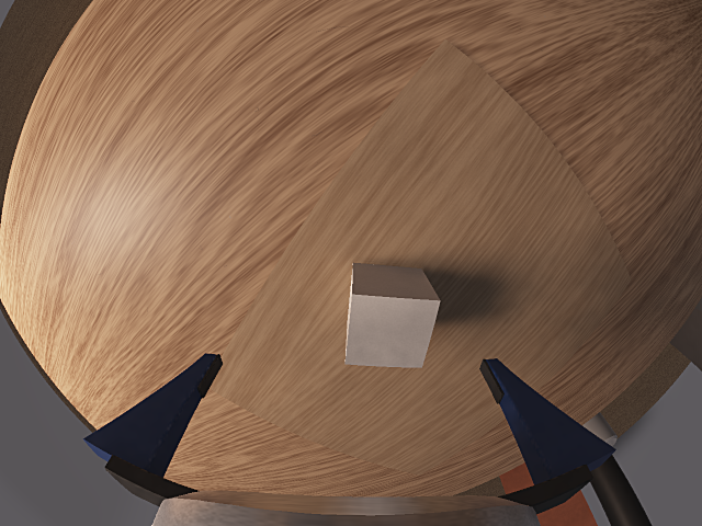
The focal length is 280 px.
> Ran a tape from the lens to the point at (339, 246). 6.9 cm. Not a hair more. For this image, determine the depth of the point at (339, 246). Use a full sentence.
The distance between the lens and the point at (339, 246) is 6.9 cm.
